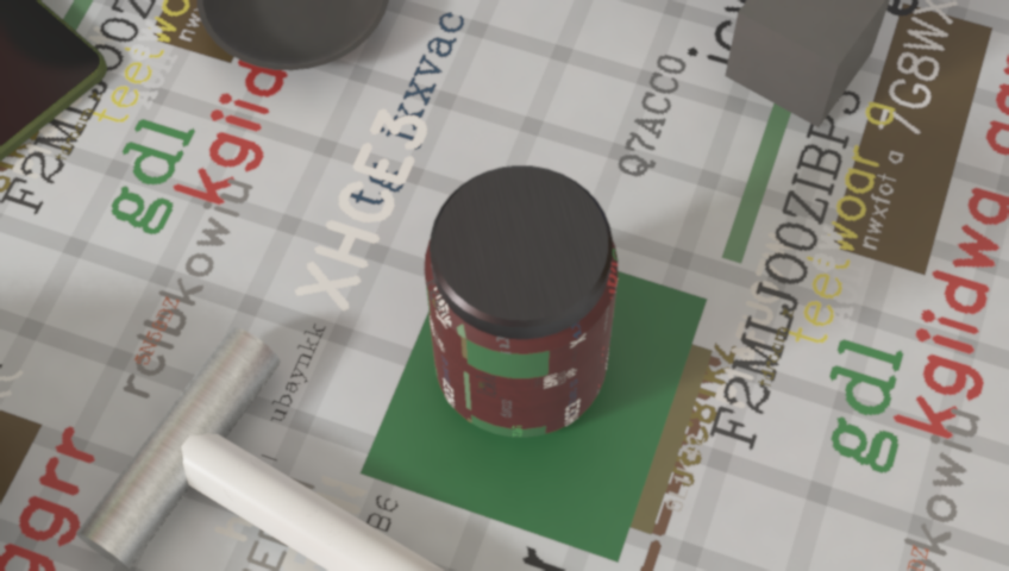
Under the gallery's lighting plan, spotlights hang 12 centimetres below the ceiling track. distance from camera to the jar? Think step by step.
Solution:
Actual size ~ 7.3 cm
Endpoints: (427, 301), (614, 301)
Apparent size = 614 - 427 = 187 px
Focal length ~ 1600 px
Distance = focal length * actual size / apparent size = 1600 * 7.3 / 187 = 62.5 cm
